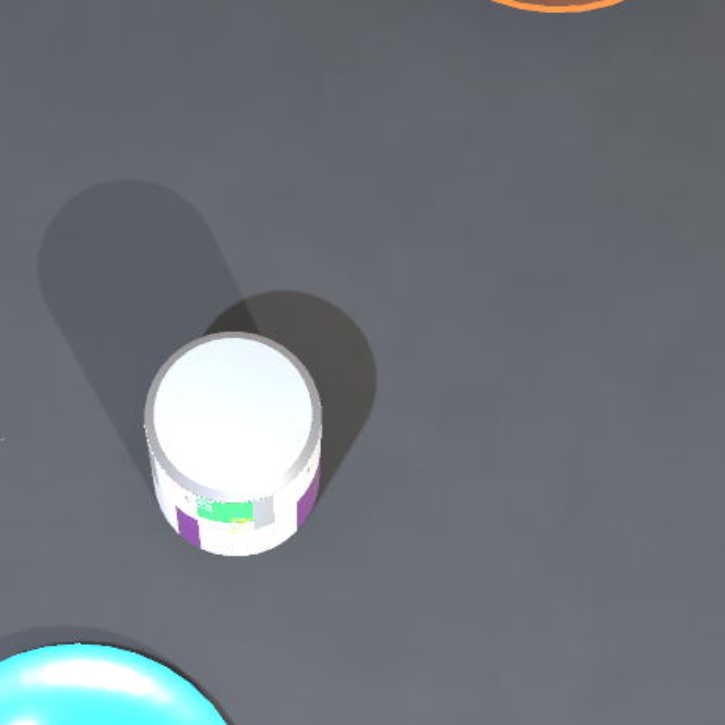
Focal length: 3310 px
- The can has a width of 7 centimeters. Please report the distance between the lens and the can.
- roughly 134 centimeters
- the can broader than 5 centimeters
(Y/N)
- Y
